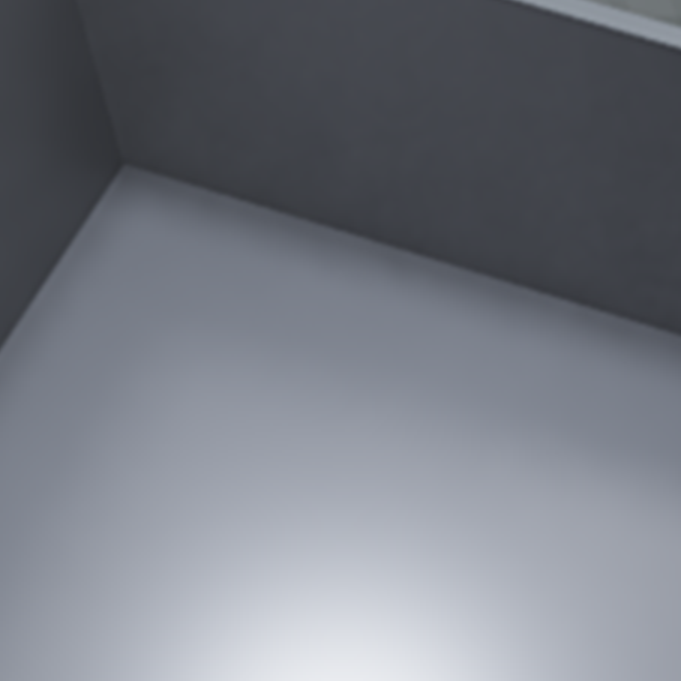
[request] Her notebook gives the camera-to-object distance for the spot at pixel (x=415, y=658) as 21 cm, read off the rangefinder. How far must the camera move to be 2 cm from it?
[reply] 19 cm
